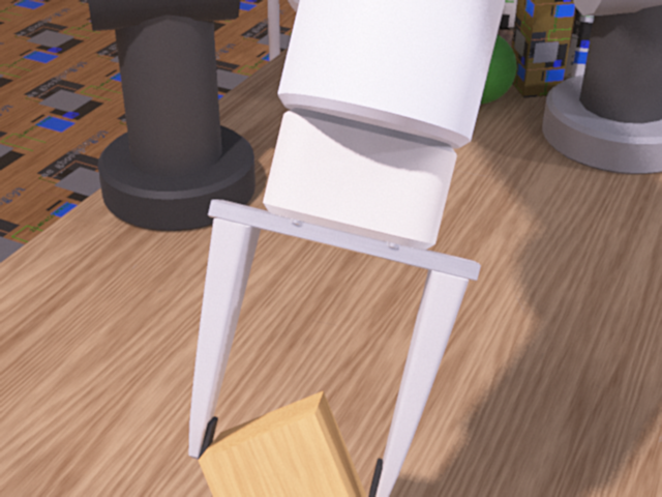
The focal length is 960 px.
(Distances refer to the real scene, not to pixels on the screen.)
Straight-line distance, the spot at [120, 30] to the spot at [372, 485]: 0.439 meters.
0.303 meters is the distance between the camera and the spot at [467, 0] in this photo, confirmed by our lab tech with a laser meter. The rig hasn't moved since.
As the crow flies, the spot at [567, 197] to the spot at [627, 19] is 0.146 meters.
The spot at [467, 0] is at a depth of 0.303 meters.
